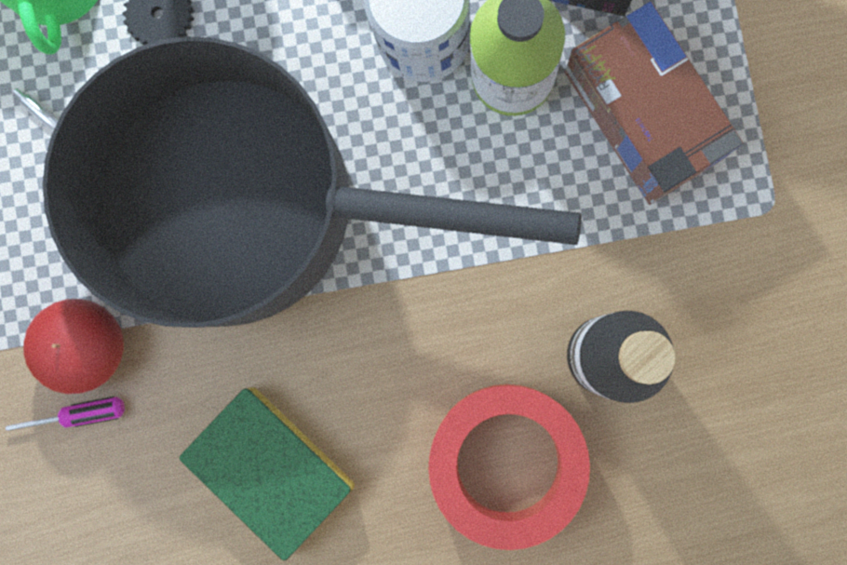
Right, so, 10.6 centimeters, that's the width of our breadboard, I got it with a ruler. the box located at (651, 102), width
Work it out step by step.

Depth: about 87.3 cm
Edges: (602, 132), (696, 72)
Span in pixels = sqrt((696 - 602)^2 + (132 - 72)^2) = 112 px
Focal length: about 1190 px
Real span = depth * span in pixels / focal length = 87.3 * 112 / 1190 = 8.2 cm
